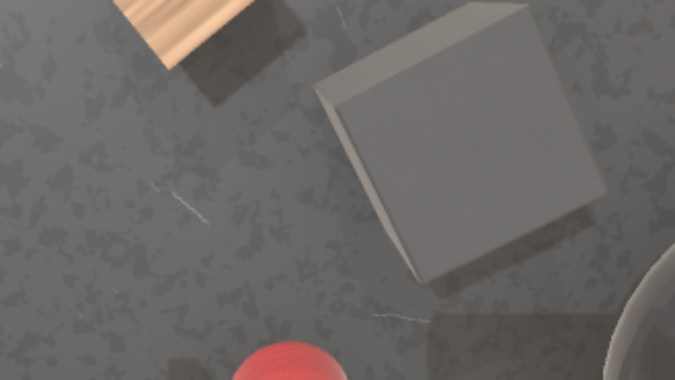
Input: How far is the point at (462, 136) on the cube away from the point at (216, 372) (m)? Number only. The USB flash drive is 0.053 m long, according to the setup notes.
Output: 0.115
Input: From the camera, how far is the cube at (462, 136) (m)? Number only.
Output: 0.198
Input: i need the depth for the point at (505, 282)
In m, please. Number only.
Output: 0.263
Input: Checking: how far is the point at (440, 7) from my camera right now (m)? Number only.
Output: 0.241
